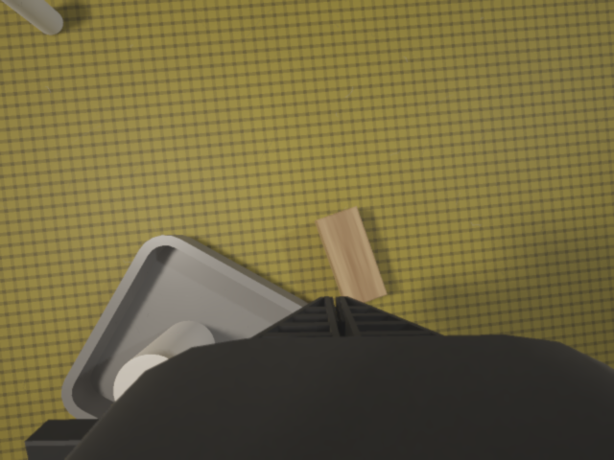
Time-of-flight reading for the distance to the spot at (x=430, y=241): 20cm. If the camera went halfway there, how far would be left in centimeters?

10

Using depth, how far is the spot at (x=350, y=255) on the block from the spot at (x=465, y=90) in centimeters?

13.9

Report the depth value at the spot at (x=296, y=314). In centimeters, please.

7.5

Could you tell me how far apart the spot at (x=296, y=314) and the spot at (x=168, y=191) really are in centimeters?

15.4

